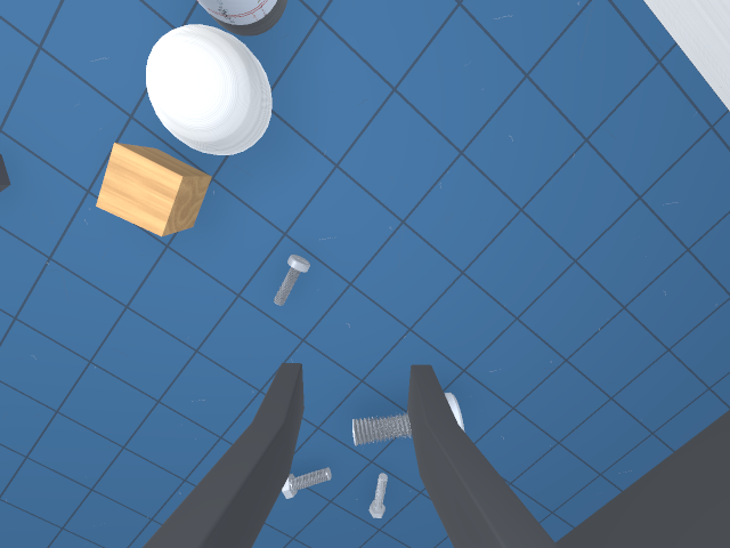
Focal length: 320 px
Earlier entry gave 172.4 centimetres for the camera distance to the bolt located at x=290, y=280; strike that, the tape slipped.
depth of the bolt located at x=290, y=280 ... 22.6 centimetres
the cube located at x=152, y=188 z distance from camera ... 18.1 centimetres
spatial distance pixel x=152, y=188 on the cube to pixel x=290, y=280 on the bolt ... 9.6 centimetres
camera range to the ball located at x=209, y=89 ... 14.9 centimetres
